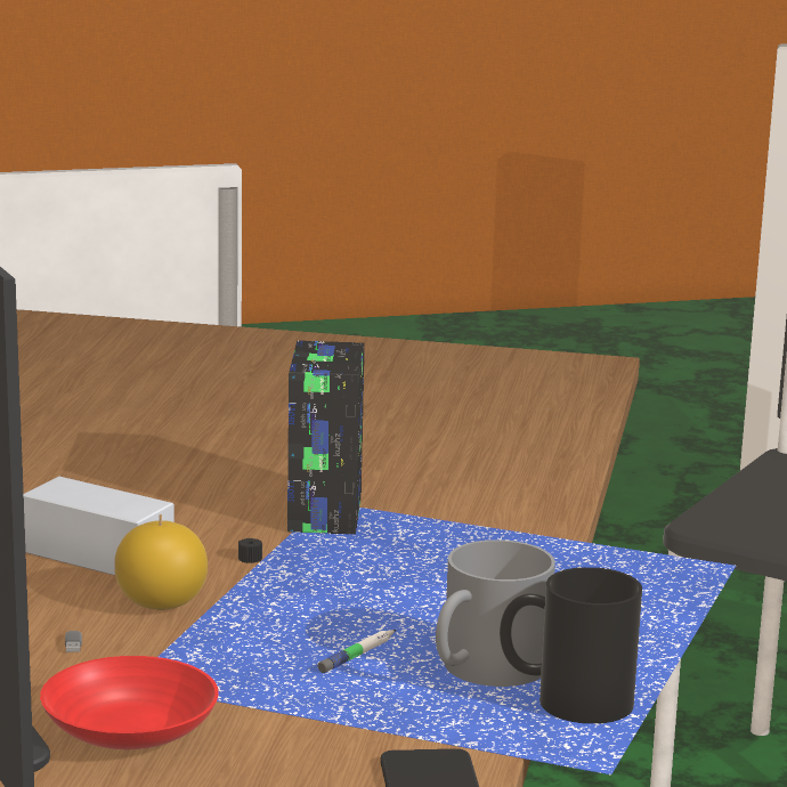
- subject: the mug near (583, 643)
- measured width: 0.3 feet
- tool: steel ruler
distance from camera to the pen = 5.4 feet
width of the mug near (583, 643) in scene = 0.3 feet
